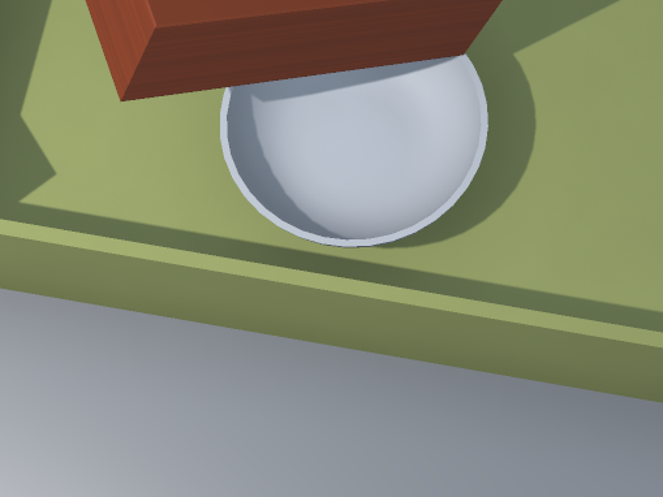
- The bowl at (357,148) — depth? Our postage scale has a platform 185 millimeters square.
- Depth: 876 millimeters.
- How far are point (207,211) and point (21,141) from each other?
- Just about 88 millimeters.
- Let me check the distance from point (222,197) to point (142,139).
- Roughly 44 millimeters in a straight line.
